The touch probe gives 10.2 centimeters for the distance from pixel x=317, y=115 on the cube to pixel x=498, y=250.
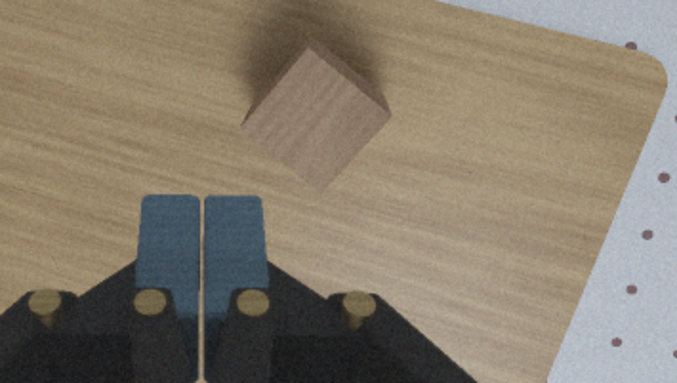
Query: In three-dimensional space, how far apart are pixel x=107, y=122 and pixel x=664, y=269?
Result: 22.7 centimeters
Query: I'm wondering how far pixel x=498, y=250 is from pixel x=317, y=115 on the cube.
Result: 10.2 centimeters
